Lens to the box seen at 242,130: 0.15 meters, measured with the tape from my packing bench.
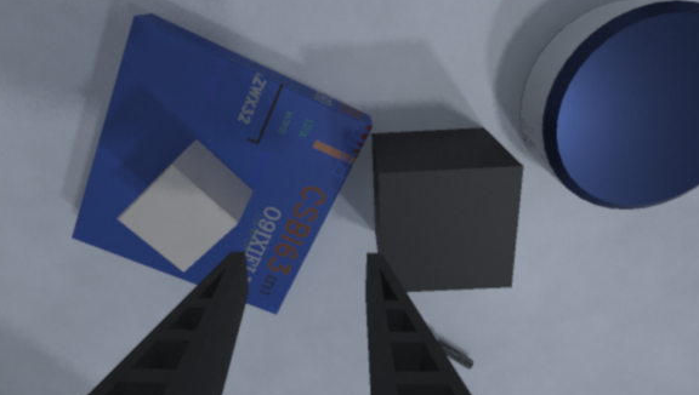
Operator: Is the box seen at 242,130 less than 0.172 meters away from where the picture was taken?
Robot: Yep
